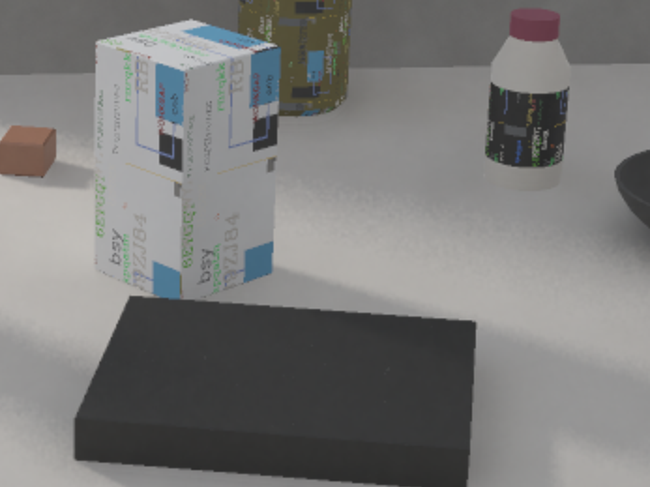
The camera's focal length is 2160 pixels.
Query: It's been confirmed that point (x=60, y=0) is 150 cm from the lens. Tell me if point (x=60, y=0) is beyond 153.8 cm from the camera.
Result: Nope.
